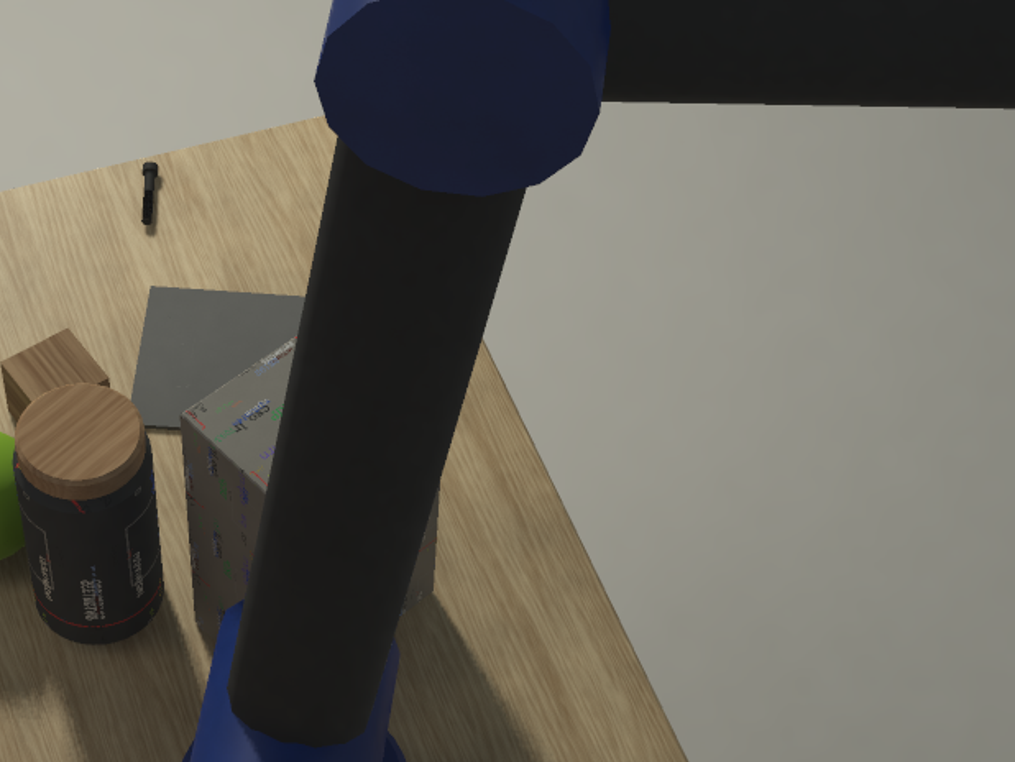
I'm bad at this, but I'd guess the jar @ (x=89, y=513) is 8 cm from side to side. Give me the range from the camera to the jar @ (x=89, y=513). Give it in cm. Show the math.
Real size ~ 6.5 cm
Endpoints: (21, 520), (157, 508)
Size in the image = sqrt((157 - 21)**2 + (520 - 508)**2) = 137 px
Focal length ~ 2480 px
Distance from the camera = focal length * real size / size in the image = 2480 * 6.5 / 137 = 117.7 cm
